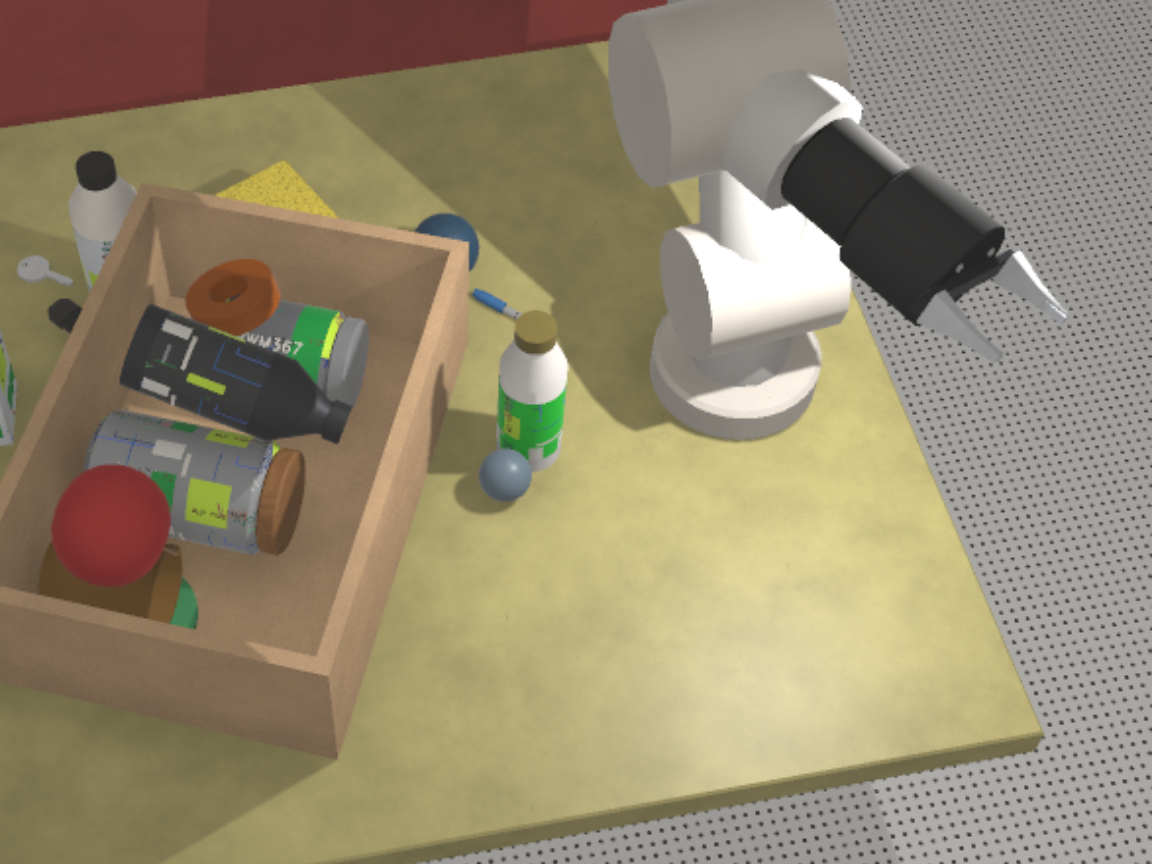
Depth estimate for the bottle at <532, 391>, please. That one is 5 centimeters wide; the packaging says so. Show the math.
Physical span ≈ 5.0 cm, as given
Endpoints: (500, 389), (565, 391)
Span in the image = sqrt((565 - 500)^2 + (391 - 389)^2) = 65 px
Focal length ≈ 1790 px
Distance from the camera = focal length * physical span / span in the image = 1790 * 5.0 / 65 = 137.7 cm
